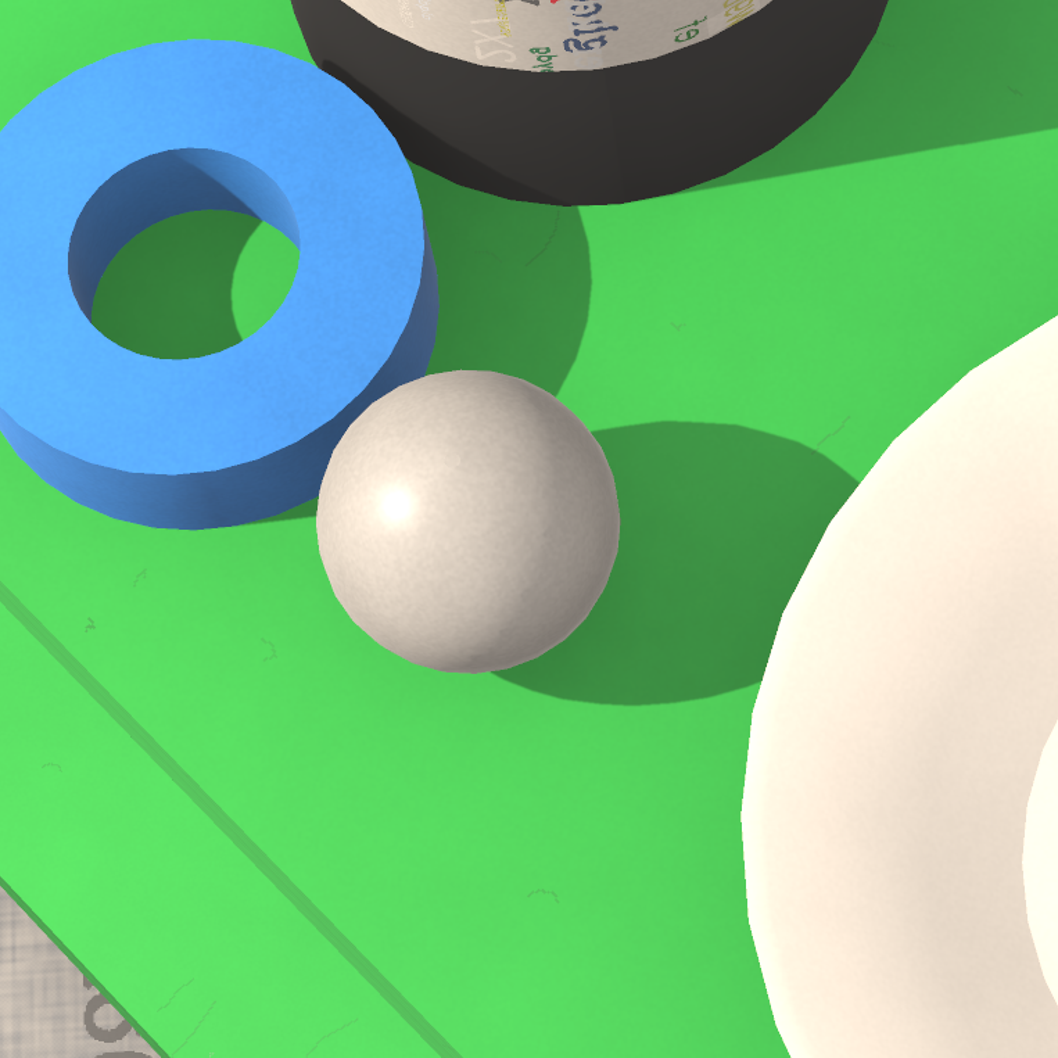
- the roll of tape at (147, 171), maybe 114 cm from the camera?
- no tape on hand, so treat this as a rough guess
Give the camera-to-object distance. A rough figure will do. 70 cm
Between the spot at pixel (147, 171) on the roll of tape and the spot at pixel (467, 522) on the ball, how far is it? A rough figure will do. 8 cm
